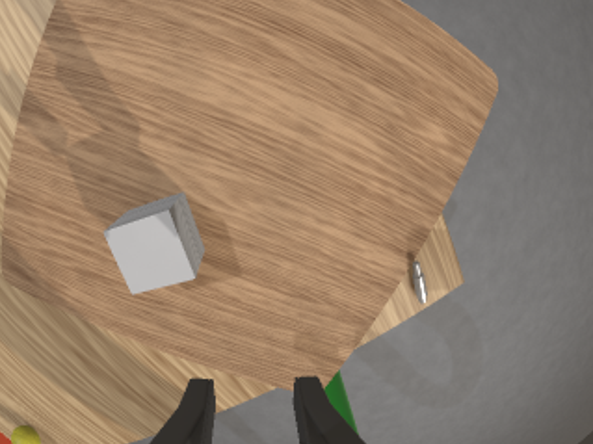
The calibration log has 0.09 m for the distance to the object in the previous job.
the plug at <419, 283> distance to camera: 0.22 m
